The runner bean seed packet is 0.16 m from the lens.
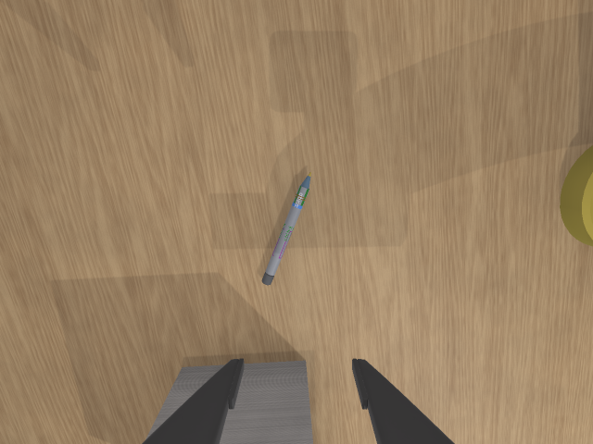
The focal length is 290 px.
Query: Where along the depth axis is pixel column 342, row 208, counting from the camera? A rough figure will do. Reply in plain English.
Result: The z-distance from the camera to pixel column 342, row 208 is 0.22 m.
